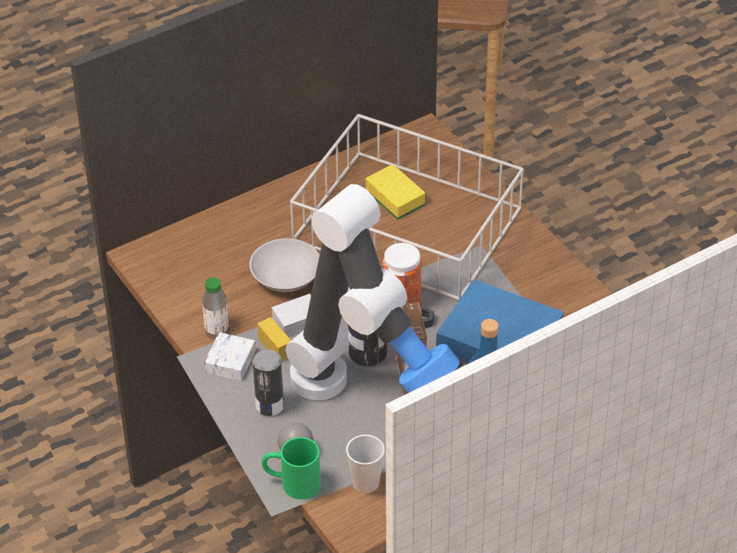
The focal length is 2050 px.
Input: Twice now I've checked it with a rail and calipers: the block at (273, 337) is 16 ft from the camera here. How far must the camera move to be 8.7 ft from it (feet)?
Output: 7.3
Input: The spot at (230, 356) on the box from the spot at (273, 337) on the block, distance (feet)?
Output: 0.4
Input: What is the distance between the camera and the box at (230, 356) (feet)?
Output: 15.9
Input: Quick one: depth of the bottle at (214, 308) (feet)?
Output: 16
